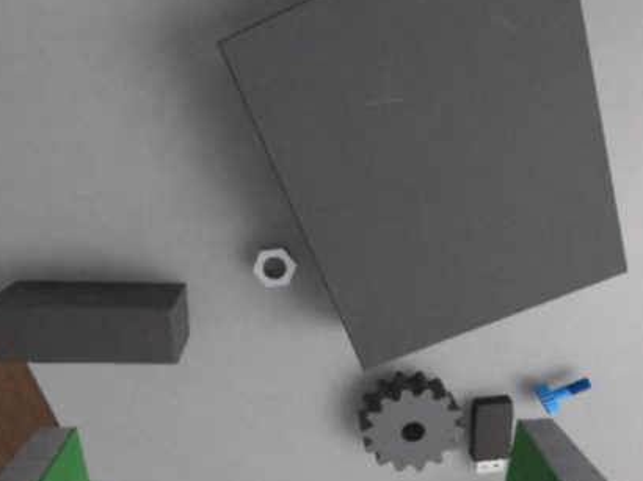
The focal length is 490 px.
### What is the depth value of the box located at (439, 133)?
165mm, roughly.

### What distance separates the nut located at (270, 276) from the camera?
Somewhere near 210mm.

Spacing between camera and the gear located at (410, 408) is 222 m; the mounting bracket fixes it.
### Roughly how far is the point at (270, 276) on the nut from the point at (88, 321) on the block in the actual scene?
Estimated: 74mm.

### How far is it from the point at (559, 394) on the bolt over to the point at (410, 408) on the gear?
They're about 74mm apart.

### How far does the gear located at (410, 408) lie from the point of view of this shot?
It looks closer to 222mm, so I'd double-check that 222 m.

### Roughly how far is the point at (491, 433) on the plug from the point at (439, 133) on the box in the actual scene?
Estimated: 157mm.

